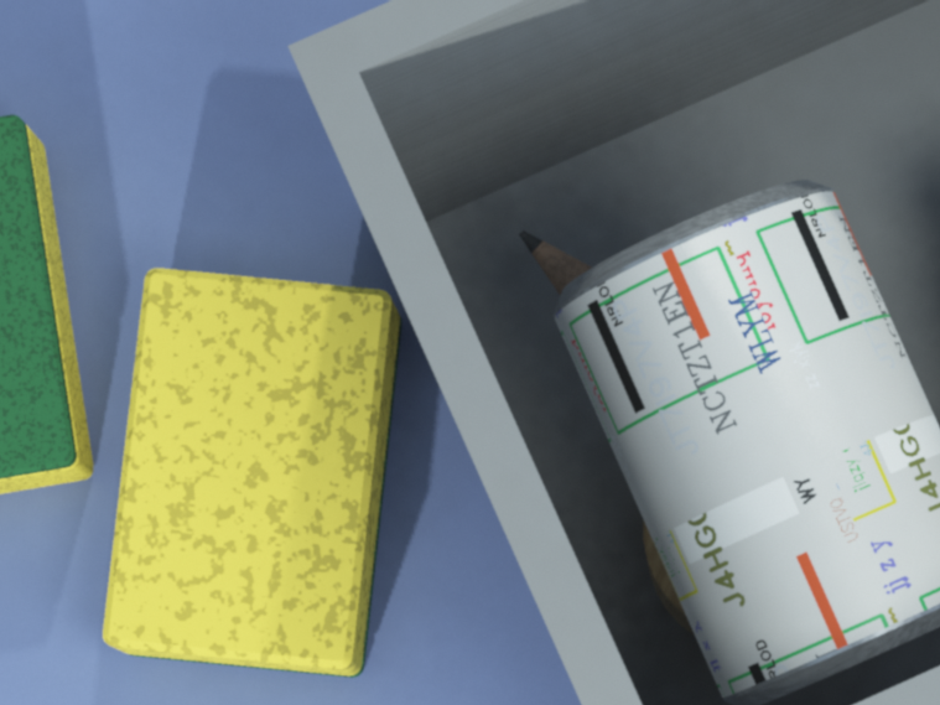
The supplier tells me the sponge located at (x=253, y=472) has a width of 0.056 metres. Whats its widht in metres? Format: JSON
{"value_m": 0.056}
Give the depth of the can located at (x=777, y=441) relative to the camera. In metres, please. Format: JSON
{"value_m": 0.642}
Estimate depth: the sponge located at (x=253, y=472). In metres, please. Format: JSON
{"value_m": 0.733}
